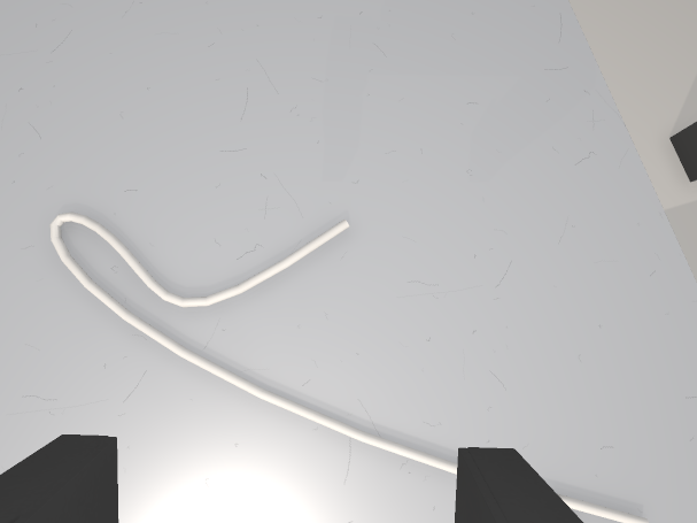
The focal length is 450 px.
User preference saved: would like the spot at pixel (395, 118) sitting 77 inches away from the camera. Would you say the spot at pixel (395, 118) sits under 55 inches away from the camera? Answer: Yes
